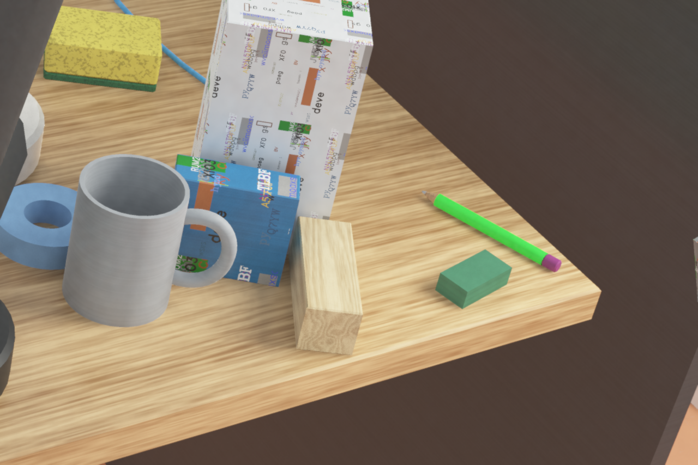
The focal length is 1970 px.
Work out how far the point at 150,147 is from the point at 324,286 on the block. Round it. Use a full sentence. Between the point at 324,286 on the block and the point at 150,147, the distance is 0.2m.
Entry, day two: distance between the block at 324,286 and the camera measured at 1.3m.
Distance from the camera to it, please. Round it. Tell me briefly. The camera depth at the block at 324,286 is 1.3m.
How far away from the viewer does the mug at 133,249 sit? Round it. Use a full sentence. The mug at 133,249 has a depth from the camera of 1.2m.
